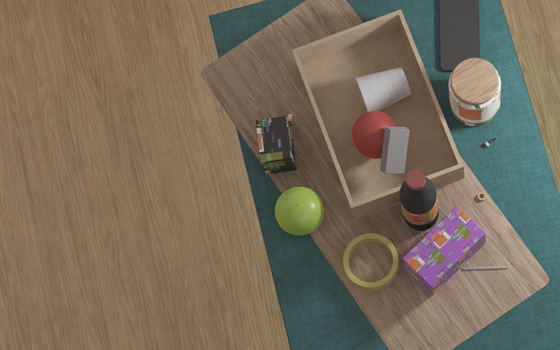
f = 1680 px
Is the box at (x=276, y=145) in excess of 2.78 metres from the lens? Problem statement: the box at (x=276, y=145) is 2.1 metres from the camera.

no

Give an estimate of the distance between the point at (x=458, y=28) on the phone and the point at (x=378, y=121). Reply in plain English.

I get 0.18 metres.

